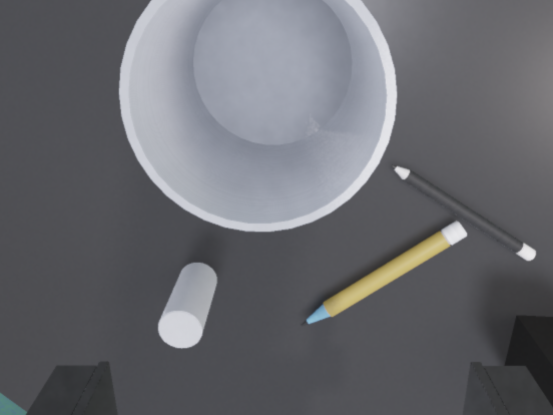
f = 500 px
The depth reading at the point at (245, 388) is 34 cm.
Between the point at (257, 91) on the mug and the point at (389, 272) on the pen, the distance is 13 cm.
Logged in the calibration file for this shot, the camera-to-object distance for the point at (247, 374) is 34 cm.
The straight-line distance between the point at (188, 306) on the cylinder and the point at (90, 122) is 12 cm.
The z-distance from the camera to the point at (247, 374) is 34 cm.
